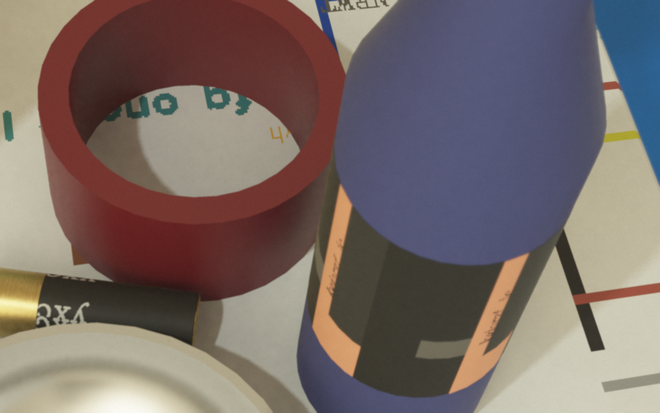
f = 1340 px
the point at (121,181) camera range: 38.7 cm
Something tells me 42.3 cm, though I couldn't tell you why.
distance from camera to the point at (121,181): 38.7 cm
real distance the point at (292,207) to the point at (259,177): 5.6 cm
